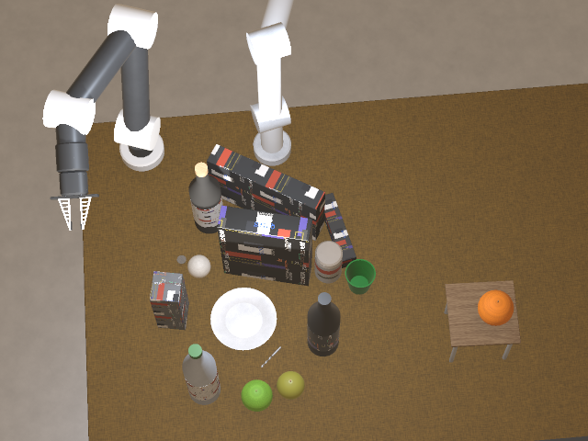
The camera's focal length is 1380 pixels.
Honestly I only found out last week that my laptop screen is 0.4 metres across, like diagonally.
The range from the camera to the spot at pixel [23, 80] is 4.3 metres.
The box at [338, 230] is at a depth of 3.4 metres.
